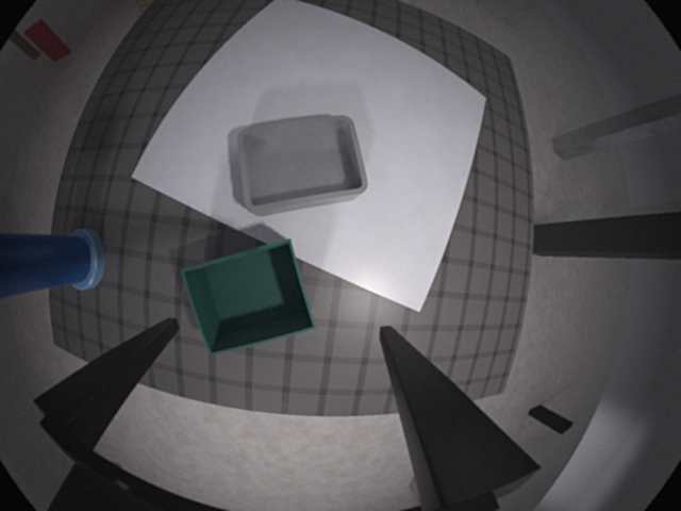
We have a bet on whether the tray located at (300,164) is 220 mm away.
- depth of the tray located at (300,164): 292 mm
